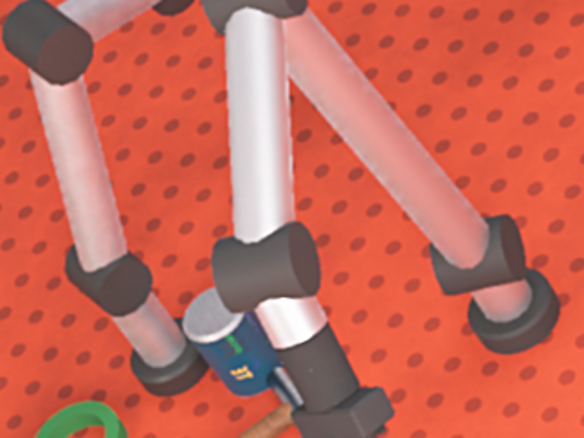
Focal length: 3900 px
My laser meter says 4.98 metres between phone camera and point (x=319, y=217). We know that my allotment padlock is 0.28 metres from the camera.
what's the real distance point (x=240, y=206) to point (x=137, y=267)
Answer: 0.65 metres
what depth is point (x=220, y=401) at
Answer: 4.85 metres
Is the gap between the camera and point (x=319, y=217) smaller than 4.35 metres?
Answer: No
